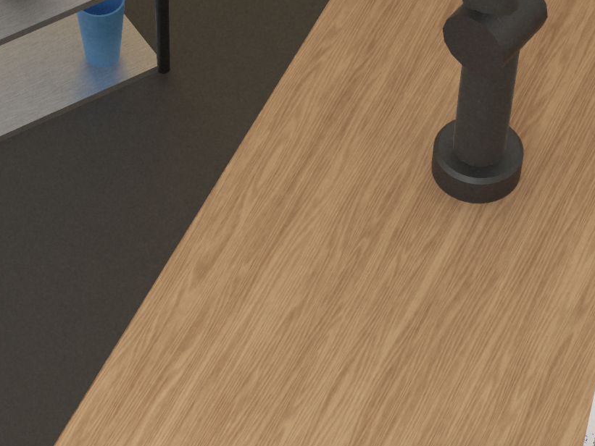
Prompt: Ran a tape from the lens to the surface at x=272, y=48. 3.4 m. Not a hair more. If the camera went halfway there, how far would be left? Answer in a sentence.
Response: It works out to 1.7 m.

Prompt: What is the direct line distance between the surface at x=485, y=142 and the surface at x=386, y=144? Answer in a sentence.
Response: I get 0.12 m.

